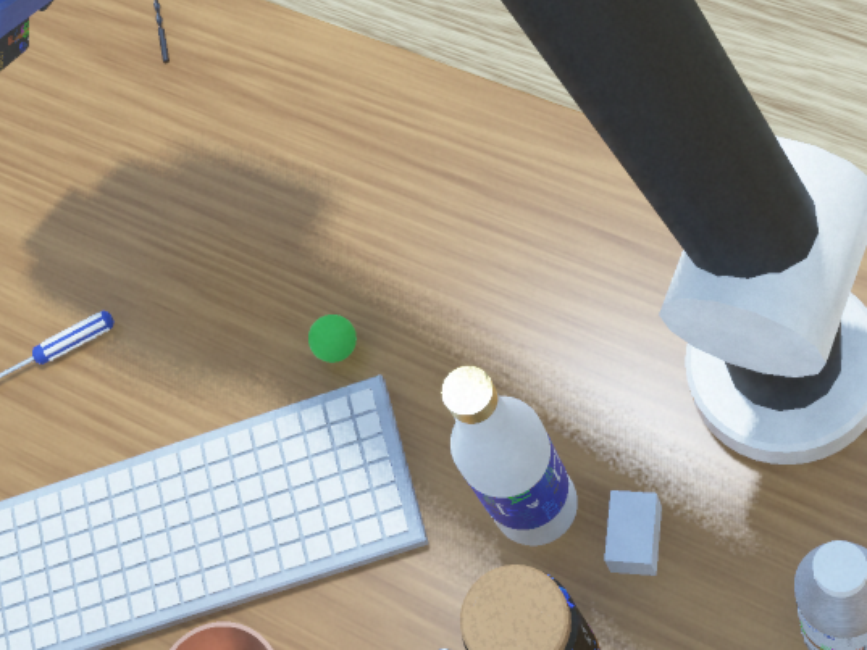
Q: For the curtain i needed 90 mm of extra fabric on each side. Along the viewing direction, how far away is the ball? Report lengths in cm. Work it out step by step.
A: True size ≈ 3.4 cm
Endpoints: (309, 338), (356, 338)
Size in pixels = 356 − 309 = 47 px
Focal length ≈ 1790 px
Distance from the camera = focal length × true size ÷ size in pixels = 1790 × 3.4 ÷ 47 = 129.5 cm
